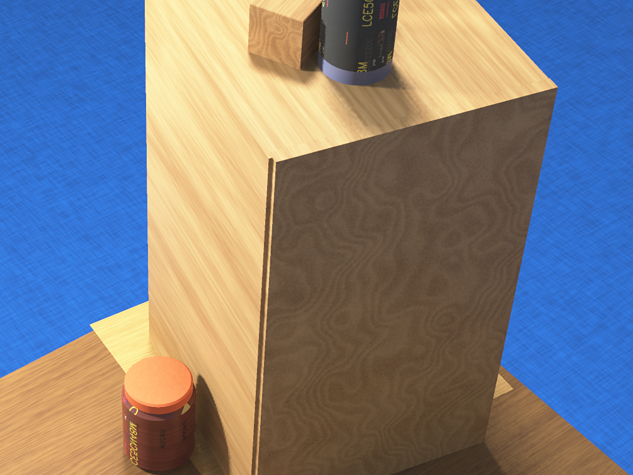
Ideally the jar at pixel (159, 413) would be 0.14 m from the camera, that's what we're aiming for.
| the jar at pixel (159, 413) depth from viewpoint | 1.65 m. |
